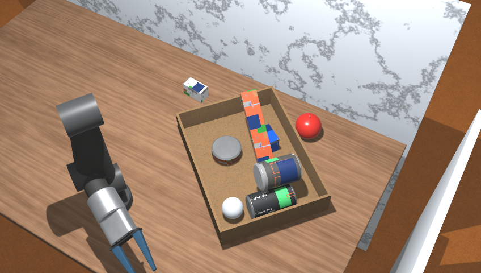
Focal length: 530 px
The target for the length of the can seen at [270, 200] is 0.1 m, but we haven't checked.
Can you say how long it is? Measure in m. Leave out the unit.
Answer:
0.13
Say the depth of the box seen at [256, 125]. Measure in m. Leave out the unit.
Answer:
1.42
